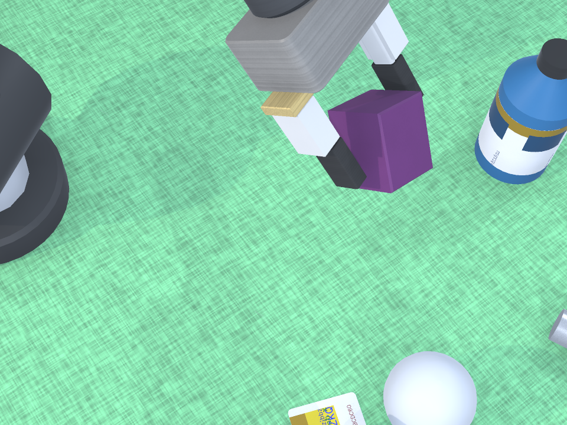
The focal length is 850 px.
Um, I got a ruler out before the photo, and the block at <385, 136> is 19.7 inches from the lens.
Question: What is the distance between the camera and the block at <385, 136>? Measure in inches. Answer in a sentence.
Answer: Measured from the camera, the block at <385, 136> is 19.7 inches away.

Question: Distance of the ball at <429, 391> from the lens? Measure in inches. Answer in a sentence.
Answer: Relative to the camera, the ball at <429, 391> sits at a depth of 26.3 inches.

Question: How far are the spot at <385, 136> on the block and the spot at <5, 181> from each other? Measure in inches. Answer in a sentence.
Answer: The segment joining the spot at <385, 136> on the block and the spot at <5, 181> has a length of 14.5 inches.

